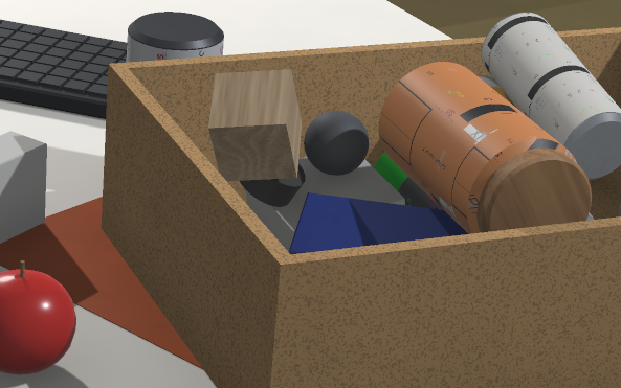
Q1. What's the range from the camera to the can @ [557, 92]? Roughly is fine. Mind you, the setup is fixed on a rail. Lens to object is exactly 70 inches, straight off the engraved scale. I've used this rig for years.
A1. 70 inches

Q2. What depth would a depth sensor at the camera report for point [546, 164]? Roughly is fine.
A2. 63 inches

